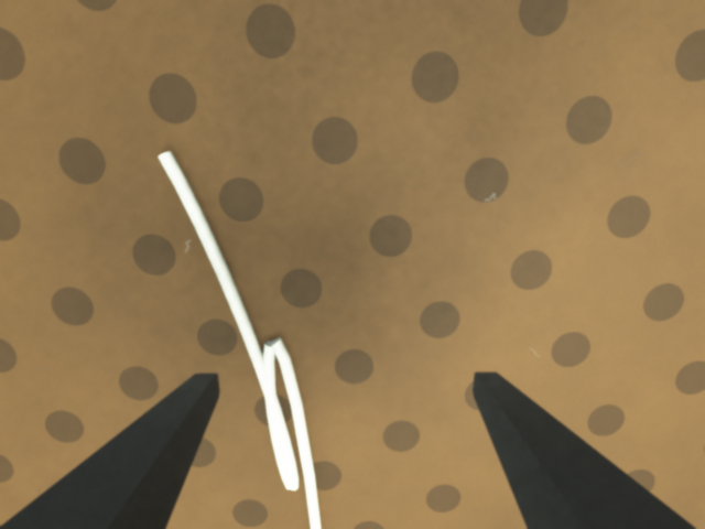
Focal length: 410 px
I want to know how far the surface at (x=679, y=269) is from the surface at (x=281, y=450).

9.1 inches

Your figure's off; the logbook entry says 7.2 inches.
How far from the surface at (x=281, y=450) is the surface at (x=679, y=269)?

7.2 inches

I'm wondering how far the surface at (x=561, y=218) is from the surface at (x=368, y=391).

4.2 inches

